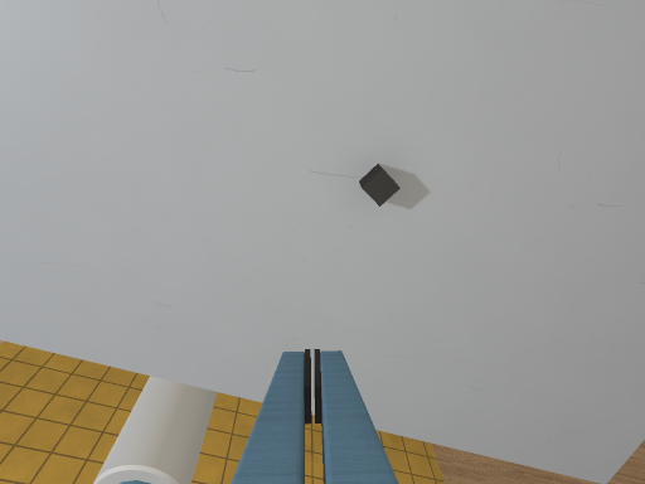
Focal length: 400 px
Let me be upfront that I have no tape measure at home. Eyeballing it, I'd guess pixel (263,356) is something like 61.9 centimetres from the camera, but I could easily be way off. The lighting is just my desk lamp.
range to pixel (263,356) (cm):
35.7
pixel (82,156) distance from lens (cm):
28.7
